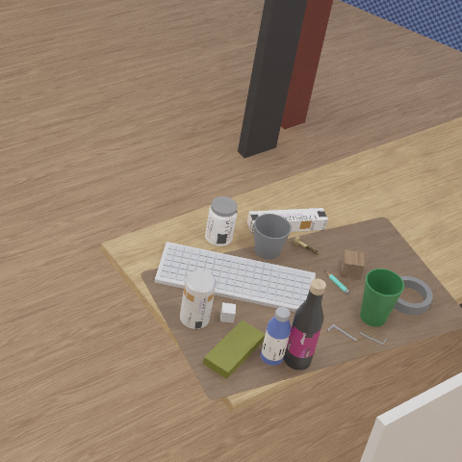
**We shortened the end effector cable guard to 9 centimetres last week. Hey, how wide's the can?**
6 centimetres

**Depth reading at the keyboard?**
231 centimetres

